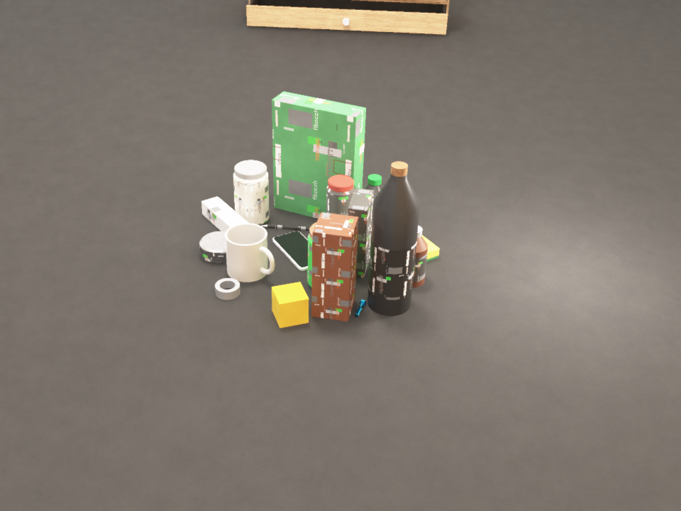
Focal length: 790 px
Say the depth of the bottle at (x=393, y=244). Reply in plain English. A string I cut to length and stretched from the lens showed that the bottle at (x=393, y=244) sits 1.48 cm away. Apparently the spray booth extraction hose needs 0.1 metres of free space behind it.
That 1.48 cm doesn't fit this picture. I'd estimate 1.48 metres.
